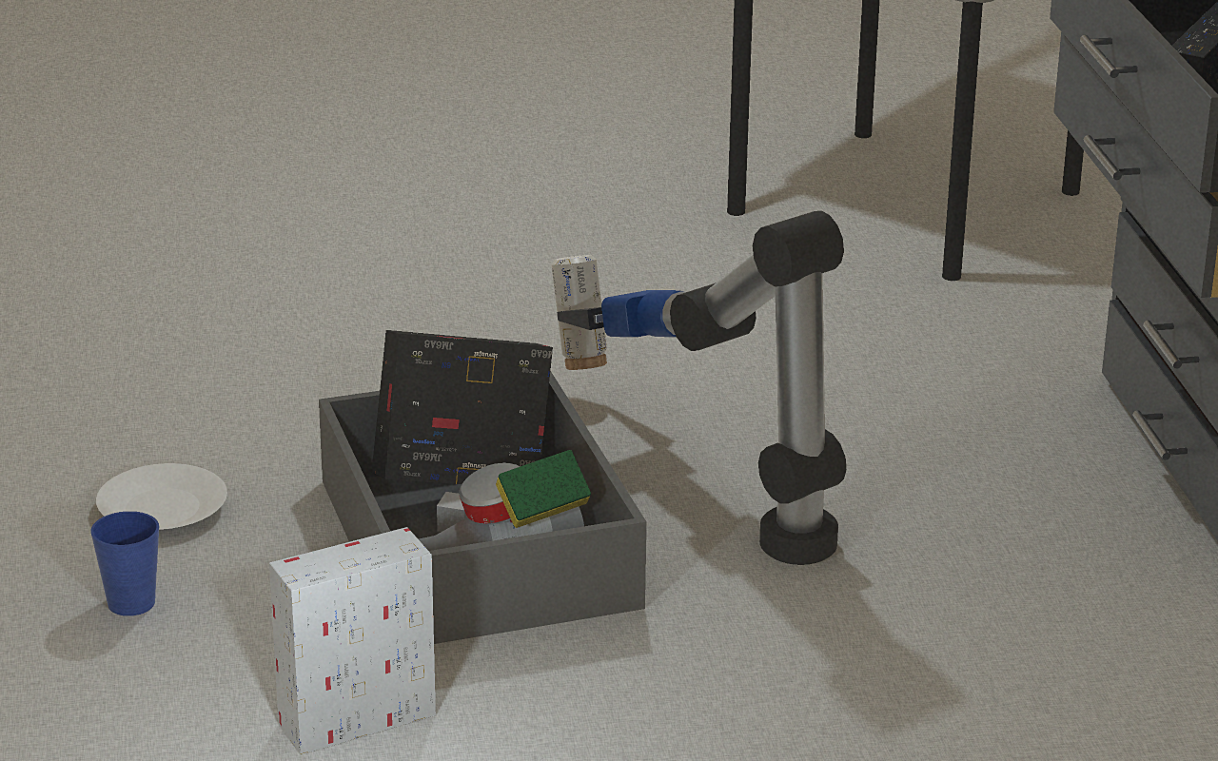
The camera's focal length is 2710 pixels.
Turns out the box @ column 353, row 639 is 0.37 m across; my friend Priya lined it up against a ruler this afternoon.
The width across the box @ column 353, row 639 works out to 0.37 m.
